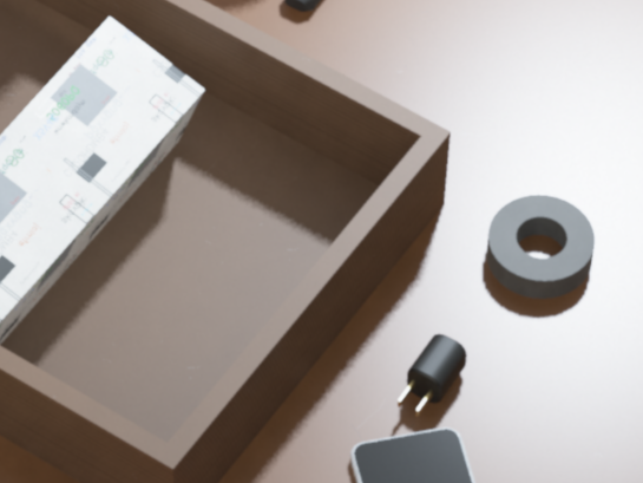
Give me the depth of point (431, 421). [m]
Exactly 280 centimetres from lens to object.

2.8 m.

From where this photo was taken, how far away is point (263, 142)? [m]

2.95 m.

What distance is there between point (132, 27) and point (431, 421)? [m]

0.42 m.

